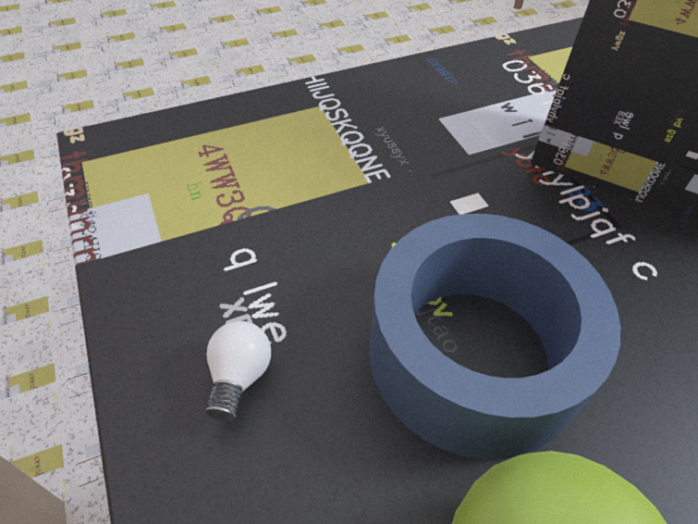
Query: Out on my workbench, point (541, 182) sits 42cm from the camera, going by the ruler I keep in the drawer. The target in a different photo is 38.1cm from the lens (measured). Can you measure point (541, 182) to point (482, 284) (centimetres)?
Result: 12.5
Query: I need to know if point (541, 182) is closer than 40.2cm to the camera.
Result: nope
